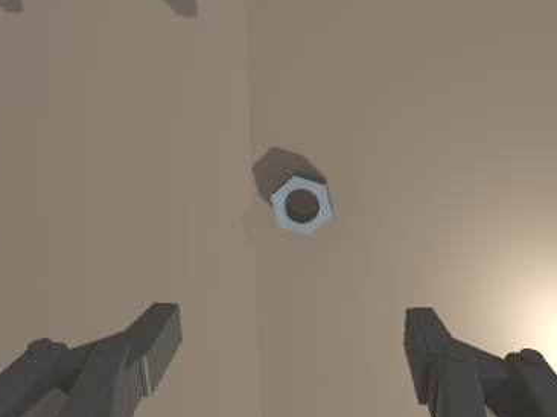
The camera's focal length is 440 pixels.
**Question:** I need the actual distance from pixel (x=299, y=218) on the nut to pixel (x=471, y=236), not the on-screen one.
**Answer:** Measured in 3D, the distance from pixel (x=299, y=218) on the nut to pixel (x=471, y=236) is 3.3 inches.

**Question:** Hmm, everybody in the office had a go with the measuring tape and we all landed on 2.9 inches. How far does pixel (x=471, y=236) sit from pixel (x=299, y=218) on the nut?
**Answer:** As the crow flies, pixel (x=299, y=218) on the nut to pixel (x=471, y=236) is 2.9 inches.

